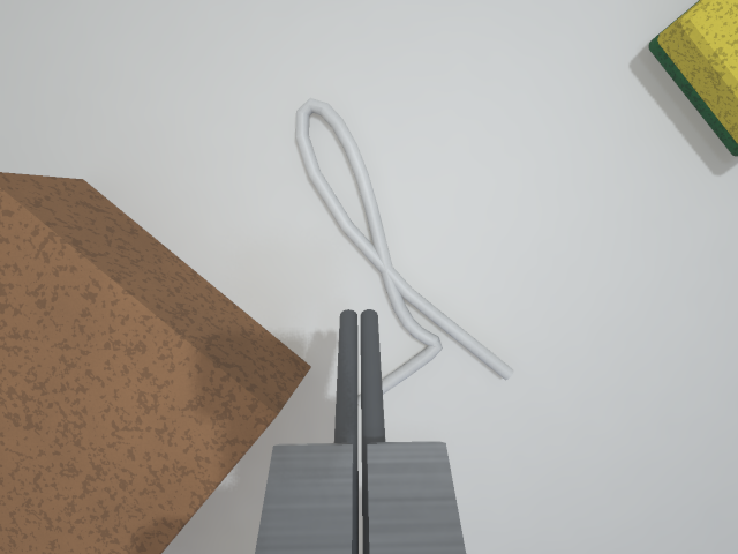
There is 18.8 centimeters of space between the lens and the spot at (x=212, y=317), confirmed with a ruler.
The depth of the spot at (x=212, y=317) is 18.8 centimeters.
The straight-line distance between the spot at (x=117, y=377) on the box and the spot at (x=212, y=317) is 4.2 centimeters.
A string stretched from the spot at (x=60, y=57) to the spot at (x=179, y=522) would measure 21.8 centimeters.
